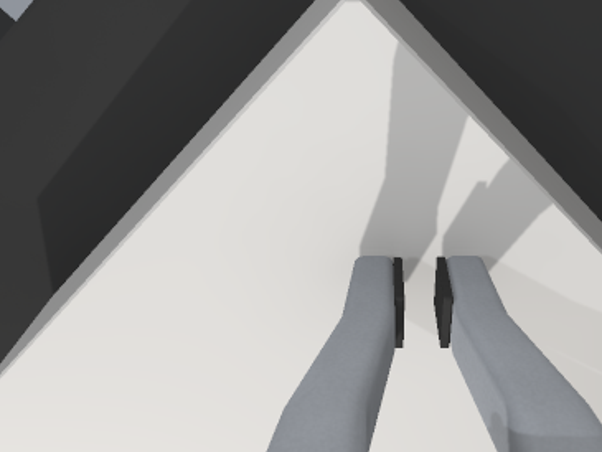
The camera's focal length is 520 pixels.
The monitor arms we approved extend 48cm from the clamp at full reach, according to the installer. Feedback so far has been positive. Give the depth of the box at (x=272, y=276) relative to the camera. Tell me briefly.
It's about 13.9cm away.
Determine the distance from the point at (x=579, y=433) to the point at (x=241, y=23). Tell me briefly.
Looks like 14.8cm.
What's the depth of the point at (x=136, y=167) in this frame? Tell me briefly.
Somewhere near 20.3cm.
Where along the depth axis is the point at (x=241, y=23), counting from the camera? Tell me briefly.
16.9cm from the camera.
